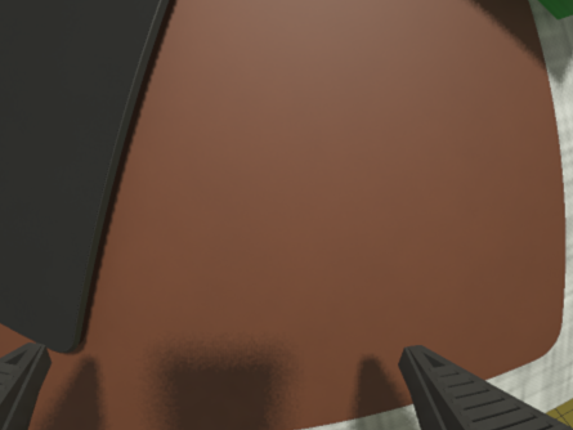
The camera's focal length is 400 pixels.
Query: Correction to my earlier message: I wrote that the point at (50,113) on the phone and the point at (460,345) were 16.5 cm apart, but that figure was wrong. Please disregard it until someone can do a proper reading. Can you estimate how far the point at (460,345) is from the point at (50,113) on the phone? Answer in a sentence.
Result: My estimate is 15 cm.
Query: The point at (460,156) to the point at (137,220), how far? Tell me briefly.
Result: ~9.8 cm
